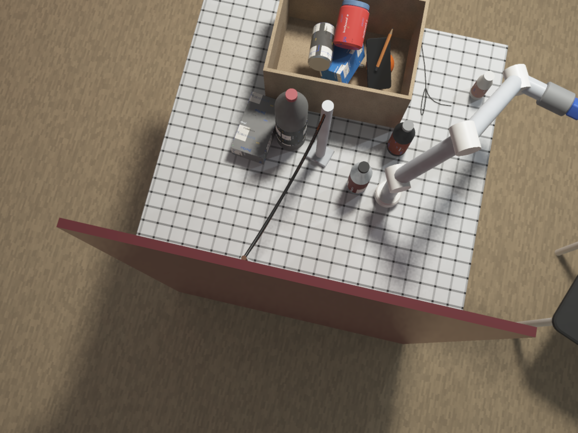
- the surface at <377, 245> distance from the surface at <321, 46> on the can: 2 feet.
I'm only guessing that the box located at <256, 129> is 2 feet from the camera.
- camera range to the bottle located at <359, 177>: 5 feet.
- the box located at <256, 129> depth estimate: 6 feet.
